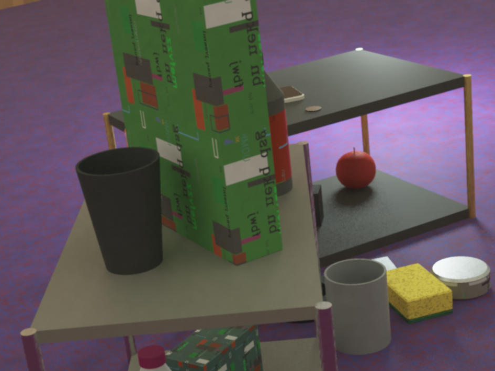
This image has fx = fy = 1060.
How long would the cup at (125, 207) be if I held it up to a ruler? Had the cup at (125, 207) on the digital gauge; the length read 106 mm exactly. 106 mm
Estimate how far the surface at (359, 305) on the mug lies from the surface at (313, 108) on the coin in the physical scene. Around 316 mm
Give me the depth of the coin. Around 1360 mm
